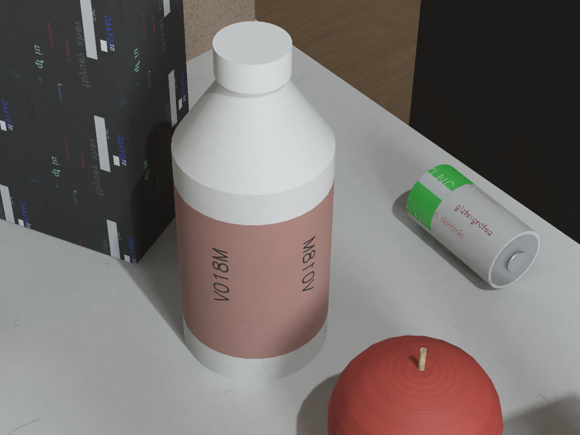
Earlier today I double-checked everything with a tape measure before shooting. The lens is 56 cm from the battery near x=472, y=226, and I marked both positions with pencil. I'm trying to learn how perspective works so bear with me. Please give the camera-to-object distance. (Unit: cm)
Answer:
56 cm.
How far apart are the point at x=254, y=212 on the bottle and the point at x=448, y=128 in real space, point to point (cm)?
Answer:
Approx. 57.4 cm.
